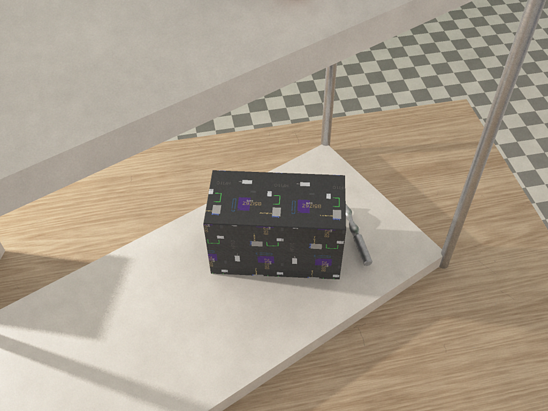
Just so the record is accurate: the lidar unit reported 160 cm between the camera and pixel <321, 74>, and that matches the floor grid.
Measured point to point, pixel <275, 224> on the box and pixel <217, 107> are 19 cm apart.
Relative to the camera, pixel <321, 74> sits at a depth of 160 cm.
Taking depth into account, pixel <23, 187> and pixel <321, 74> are 147 cm apart.
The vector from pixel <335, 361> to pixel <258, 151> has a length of 20.7 cm.
